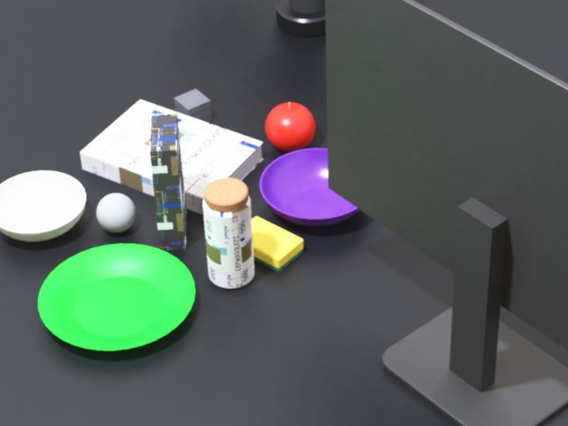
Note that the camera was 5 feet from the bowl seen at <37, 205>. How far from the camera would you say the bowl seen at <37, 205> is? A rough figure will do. That's 5 feet.
